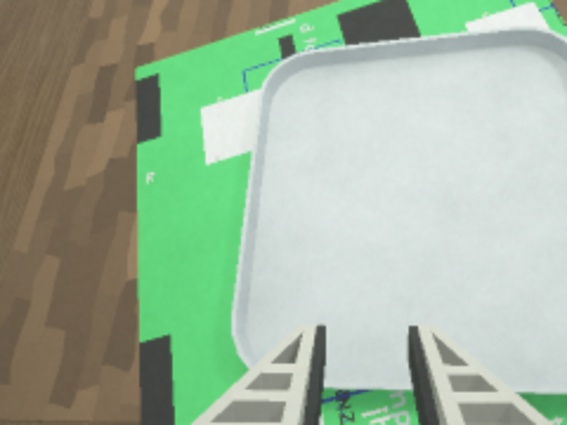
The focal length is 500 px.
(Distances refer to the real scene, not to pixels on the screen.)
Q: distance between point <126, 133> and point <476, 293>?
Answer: 33.7 cm.
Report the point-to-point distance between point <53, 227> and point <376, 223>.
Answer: 28.3 cm.
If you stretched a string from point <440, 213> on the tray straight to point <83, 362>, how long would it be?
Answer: 28.5 cm.
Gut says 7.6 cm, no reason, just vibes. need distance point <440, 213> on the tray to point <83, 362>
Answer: 28.5 cm.
